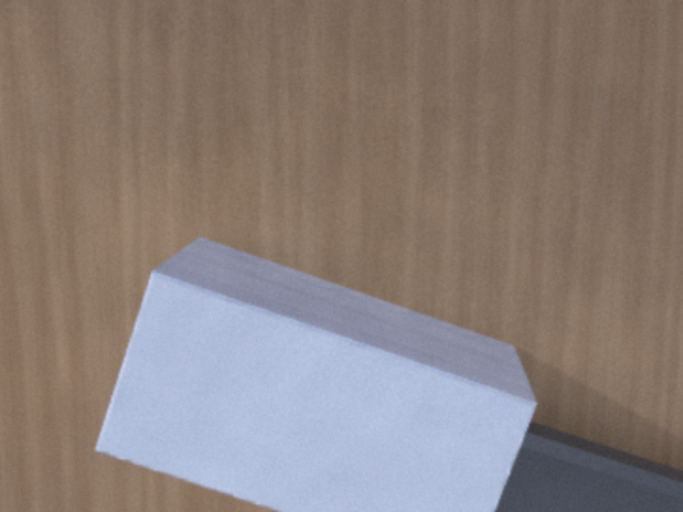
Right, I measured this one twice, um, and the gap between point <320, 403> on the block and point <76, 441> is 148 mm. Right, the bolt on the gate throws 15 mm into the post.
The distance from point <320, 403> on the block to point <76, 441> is 148 mm.
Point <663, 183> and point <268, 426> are 195 mm apart.
